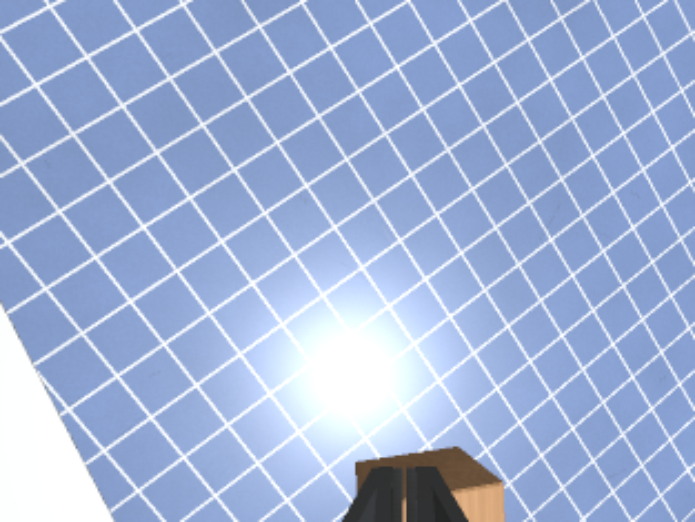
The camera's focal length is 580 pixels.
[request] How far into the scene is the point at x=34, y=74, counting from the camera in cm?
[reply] 13.8 centimeters.
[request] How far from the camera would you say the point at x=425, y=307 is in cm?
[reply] 15.4 centimeters.
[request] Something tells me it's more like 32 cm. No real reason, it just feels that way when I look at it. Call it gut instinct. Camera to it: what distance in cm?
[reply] 15.4 centimeters.
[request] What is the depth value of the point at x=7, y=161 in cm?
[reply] 13.7 centimeters.
